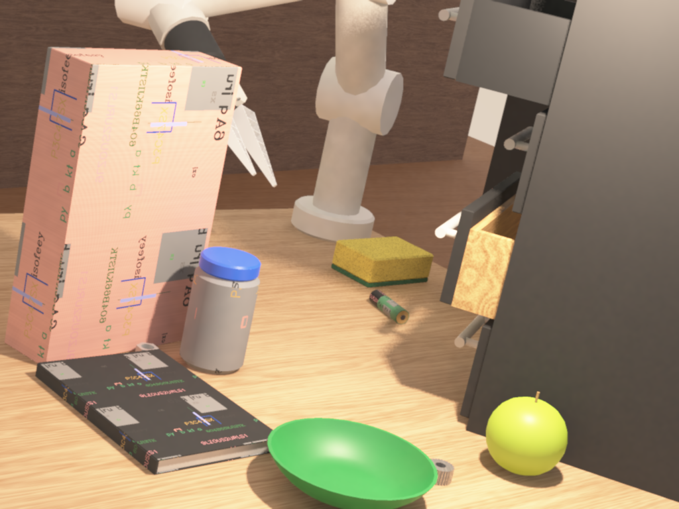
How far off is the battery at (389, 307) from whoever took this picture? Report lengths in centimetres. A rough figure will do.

about 157 centimeters

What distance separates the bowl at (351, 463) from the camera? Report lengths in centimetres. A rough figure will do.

about 117 centimeters

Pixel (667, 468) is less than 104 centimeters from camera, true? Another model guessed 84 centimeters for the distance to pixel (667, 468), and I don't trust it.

nope

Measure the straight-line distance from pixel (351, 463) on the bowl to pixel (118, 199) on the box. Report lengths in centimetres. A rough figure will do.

about 32 centimeters

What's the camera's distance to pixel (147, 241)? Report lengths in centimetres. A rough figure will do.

about 128 centimeters

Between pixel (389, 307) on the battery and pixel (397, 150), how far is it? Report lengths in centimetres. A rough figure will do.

about 498 centimeters

